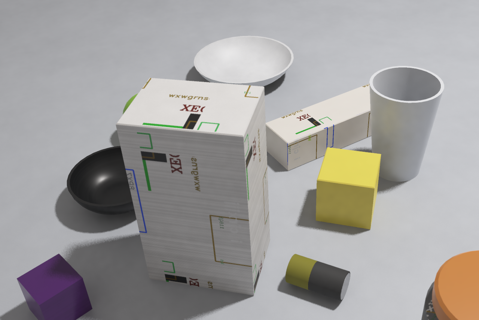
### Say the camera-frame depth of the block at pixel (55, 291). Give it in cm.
It's about 48.8cm away.

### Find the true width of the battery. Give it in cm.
Roughly 2.5cm.

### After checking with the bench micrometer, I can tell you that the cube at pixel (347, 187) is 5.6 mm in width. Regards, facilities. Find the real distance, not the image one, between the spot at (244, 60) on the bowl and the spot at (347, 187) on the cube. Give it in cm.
Around 35.4cm, point to point.

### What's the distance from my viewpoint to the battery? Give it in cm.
The battery sits about 50.5cm away.

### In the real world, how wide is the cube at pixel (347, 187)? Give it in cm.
That 5.6 mm doesn't fit this picture. I'd estimate 5.6cm.

